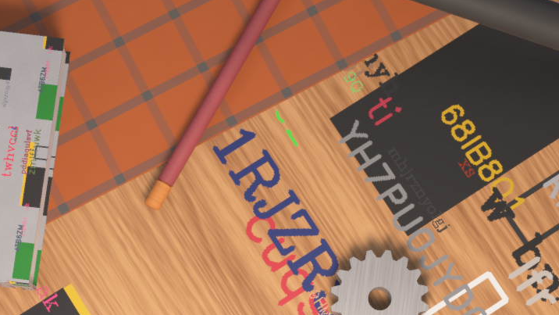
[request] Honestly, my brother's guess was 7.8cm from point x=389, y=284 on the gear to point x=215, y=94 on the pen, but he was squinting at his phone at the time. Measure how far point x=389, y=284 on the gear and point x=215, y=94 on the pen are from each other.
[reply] Around 12.9cm.
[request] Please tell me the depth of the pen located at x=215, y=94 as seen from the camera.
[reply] Maybe 80.9cm.
